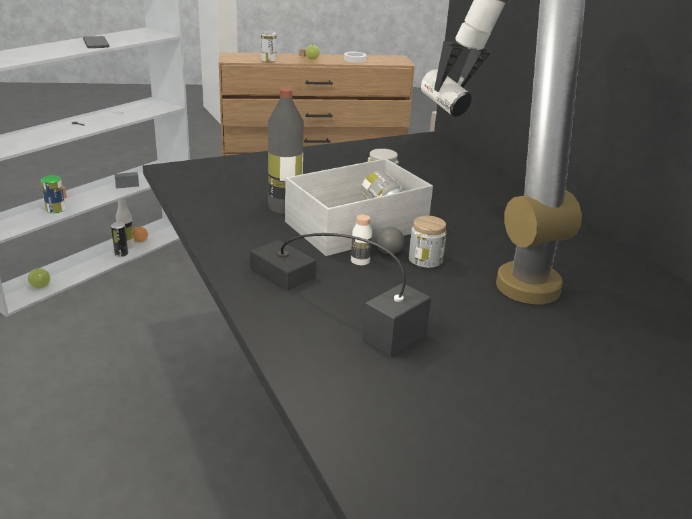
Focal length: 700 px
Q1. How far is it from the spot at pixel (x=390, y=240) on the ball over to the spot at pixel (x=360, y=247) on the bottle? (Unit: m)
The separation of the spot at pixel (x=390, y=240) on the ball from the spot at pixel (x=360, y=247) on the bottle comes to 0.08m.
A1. 0.08

